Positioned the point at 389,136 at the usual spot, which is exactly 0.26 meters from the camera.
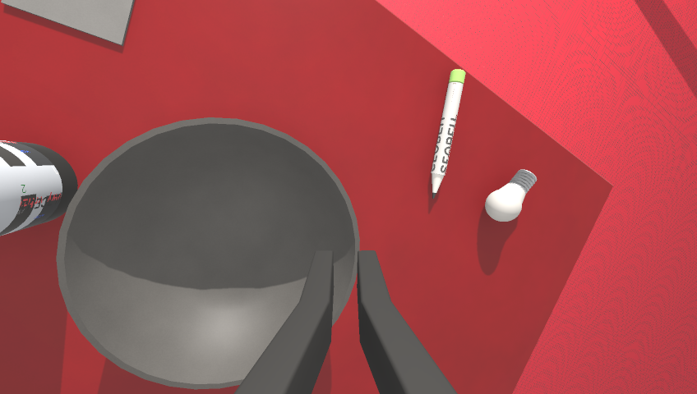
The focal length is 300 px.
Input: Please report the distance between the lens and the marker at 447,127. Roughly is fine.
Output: 0.26 meters.
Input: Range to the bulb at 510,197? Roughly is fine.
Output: 0.27 meters.
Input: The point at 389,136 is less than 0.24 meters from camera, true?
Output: No.
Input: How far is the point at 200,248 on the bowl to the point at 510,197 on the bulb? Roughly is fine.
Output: 0.26 meters.
